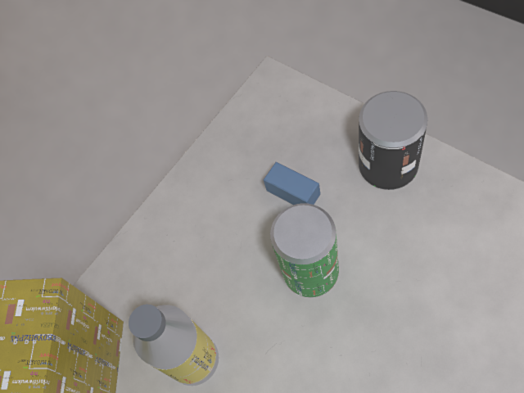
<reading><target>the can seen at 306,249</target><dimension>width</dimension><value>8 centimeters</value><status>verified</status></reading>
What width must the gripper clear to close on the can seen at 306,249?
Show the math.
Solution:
Real size ~ 8.0 cm (your figure)
No estimate is needed, so the answer is 8.0 cm.
